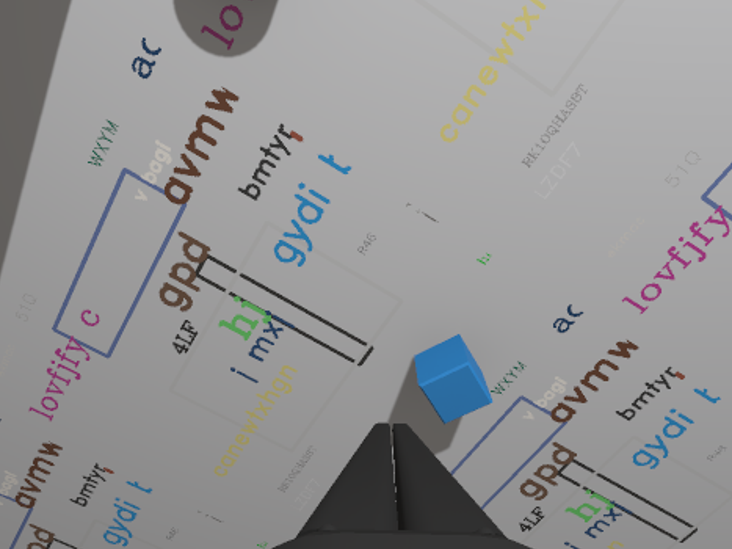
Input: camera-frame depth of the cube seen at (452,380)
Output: 0.202 meters.
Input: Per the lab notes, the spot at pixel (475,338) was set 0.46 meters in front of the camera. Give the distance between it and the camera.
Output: 0.46 meters.
